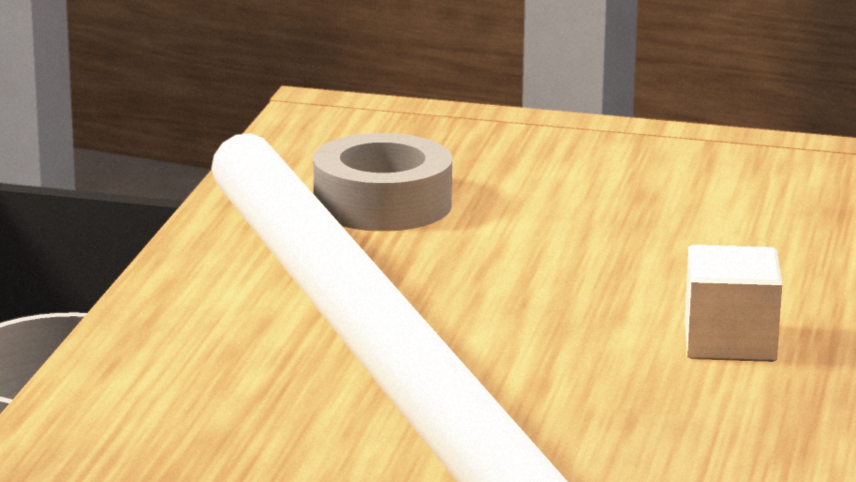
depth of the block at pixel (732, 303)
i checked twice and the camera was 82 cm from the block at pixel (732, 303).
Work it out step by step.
Depth ≈ 82.0 cm, as given
Answer: 82.0 cm
